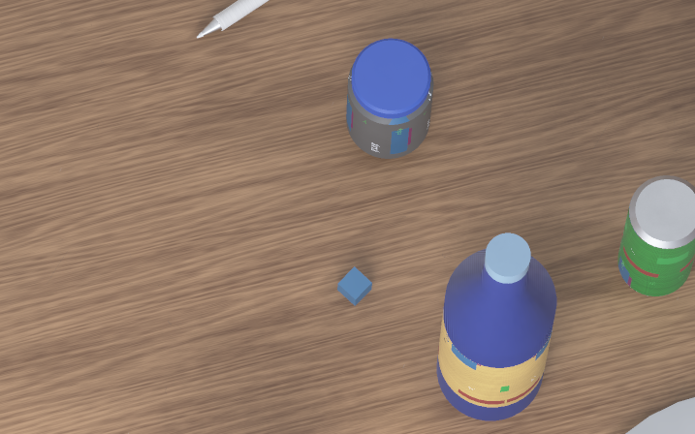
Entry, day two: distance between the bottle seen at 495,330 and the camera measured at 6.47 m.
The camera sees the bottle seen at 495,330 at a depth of 6.47 m.
